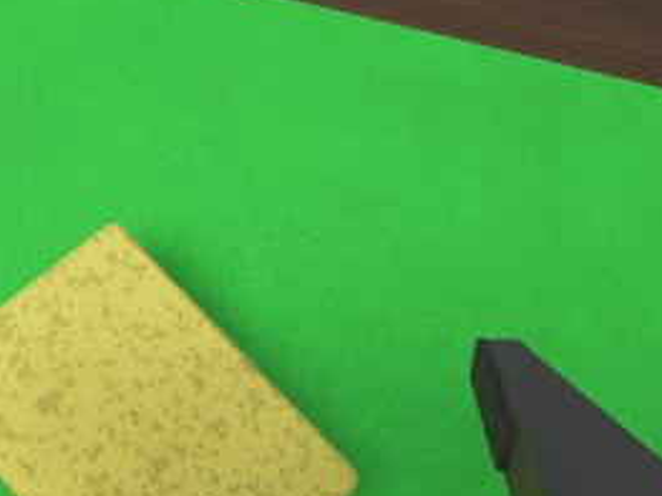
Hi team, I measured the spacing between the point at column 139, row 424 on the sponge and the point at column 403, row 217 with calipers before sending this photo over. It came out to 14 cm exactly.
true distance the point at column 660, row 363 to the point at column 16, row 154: 26 cm
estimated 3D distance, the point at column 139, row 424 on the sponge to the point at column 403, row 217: 14 cm
